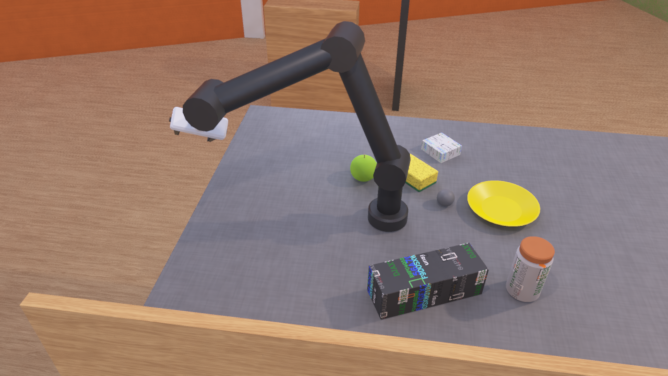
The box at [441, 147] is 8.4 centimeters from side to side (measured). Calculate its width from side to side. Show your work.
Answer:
Real size ≈ 8.4 cm (your figure)
Answer: 8.4 cm
